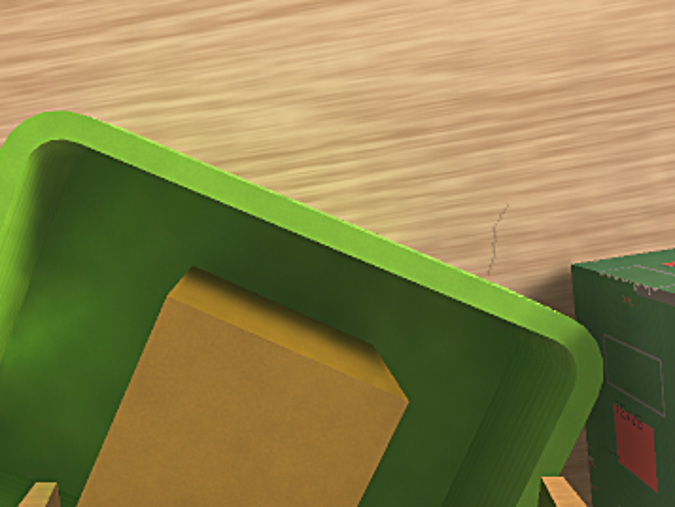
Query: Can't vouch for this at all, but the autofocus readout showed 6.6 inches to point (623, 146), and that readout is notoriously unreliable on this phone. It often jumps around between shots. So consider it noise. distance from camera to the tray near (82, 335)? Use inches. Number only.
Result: 8.4
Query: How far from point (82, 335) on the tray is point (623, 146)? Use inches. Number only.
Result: 6.4
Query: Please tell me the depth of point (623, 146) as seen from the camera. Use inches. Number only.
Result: 8.9
